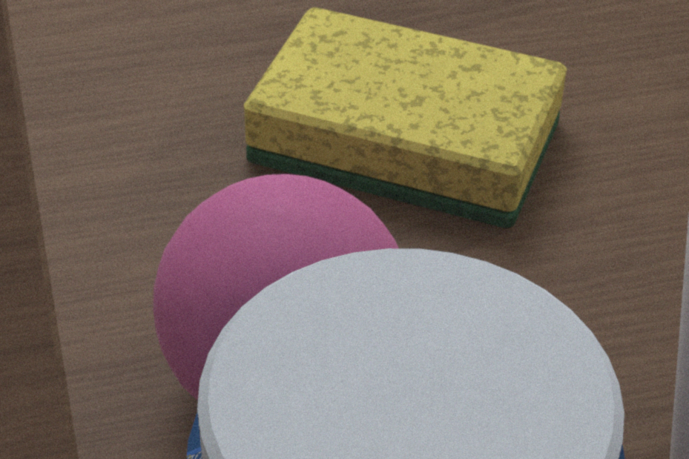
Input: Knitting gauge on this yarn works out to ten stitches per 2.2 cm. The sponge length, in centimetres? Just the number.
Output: 9.2
